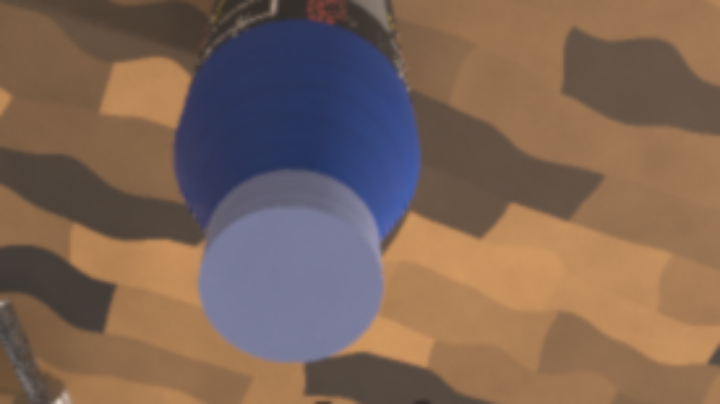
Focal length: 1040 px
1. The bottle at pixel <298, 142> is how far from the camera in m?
Measured from the camera, the bottle at pixel <298, 142> is 0.18 meters away.
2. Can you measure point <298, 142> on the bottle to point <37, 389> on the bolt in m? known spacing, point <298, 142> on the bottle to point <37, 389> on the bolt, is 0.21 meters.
In the real scene, point <298, 142> on the bottle and point <37, 389> on the bolt are separated by 0.21 meters, point to point.
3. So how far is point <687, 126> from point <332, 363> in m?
The direct distance between point <687, 126> and point <332, 363> works out to 0.14 meters.
